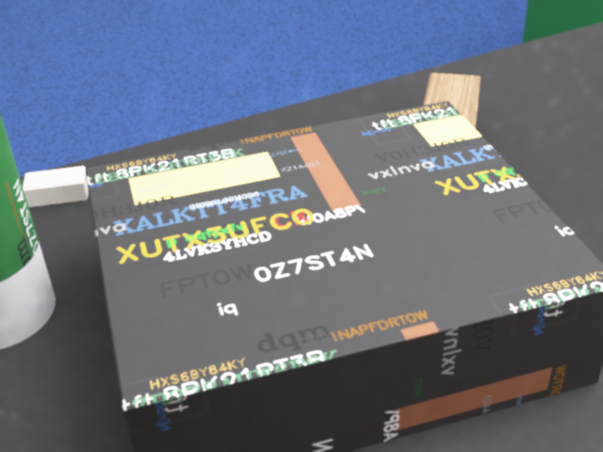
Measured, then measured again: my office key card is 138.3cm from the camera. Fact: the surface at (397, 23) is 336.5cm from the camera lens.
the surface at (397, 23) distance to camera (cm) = 336.5
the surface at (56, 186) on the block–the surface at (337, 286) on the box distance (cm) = 27.8
